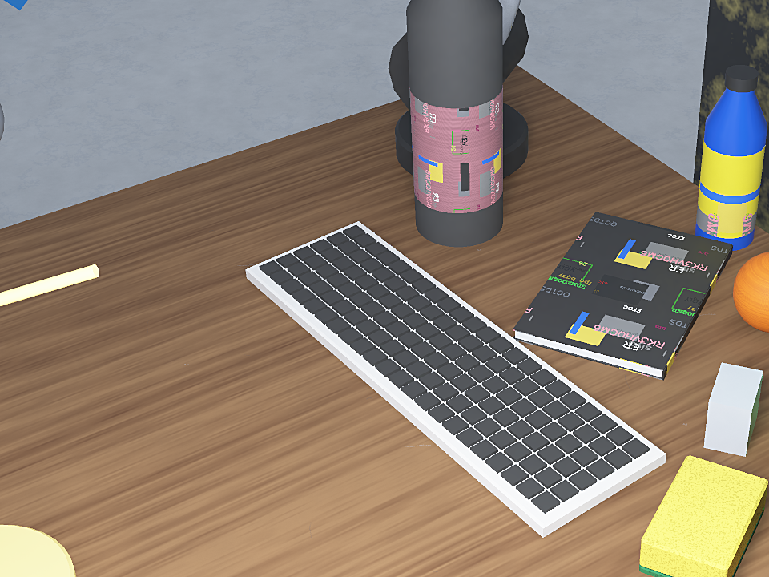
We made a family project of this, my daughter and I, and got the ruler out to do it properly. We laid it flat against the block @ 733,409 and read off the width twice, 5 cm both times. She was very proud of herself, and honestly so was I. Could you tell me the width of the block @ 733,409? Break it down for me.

Real size ≈ 5.0 cm (given)
There's nothing to calculate: the width is 5.0 cm.
